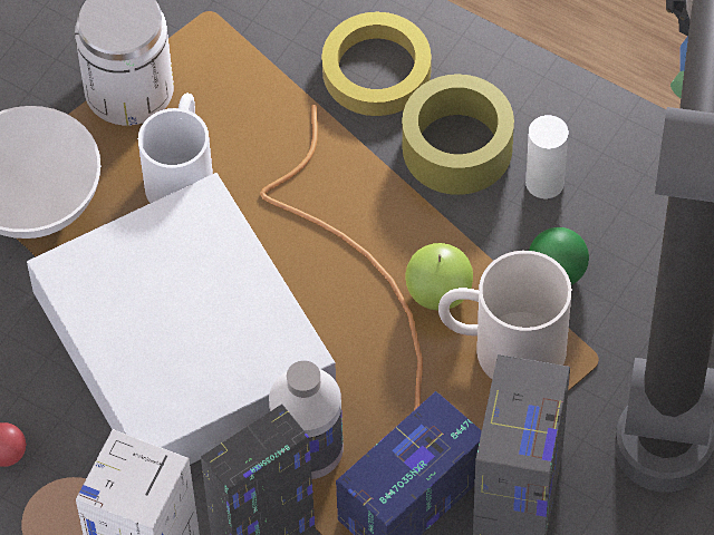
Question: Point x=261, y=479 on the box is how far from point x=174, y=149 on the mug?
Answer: 0.45 m.

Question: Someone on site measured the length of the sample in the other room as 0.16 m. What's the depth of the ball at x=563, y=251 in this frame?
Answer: 2.86 m.

